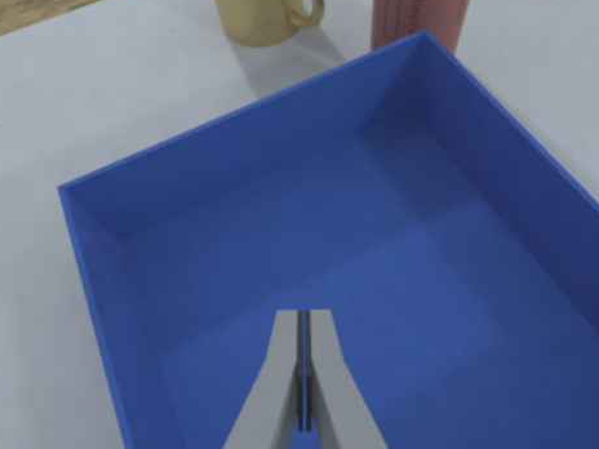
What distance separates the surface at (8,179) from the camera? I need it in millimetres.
Approximately 347 mm

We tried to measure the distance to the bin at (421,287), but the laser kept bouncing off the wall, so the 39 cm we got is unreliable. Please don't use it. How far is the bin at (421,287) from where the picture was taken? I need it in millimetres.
Approximately 277 mm

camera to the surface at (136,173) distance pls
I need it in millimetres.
Approximately 263 mm

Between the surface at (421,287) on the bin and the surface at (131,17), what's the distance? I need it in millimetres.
Approximately 364 mm

